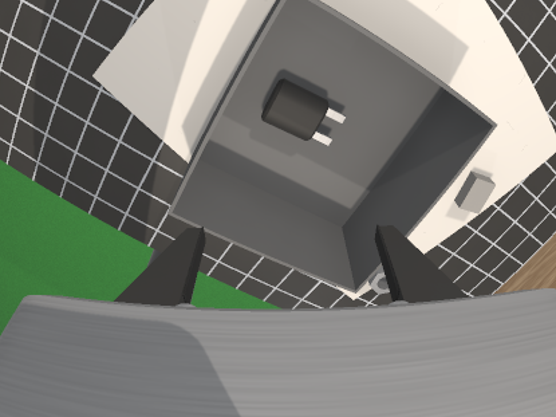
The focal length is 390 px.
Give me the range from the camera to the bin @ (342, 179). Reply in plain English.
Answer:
34.9 cm.
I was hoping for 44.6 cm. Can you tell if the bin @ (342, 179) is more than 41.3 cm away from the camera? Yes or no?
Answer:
No.
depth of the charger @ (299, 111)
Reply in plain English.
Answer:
About 29 cm from the camera.
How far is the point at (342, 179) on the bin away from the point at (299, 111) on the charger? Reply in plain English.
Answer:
roughly 8.6 cm
